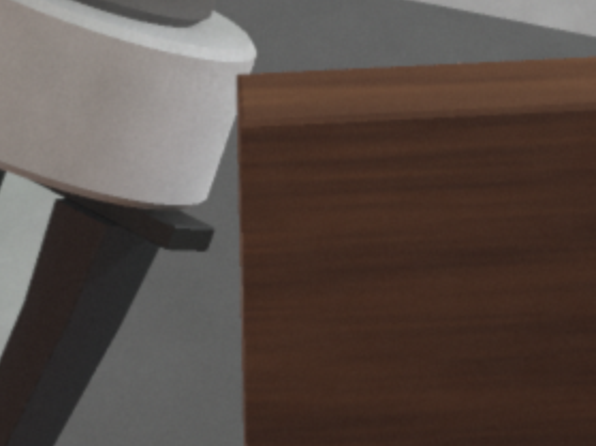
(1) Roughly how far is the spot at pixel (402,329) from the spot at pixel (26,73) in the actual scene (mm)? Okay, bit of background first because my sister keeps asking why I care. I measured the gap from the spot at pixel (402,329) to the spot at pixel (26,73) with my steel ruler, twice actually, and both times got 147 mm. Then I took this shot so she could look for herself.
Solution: I get 147 mm.
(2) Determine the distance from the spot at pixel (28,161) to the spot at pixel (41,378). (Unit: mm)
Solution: Straight line: 47 mm.
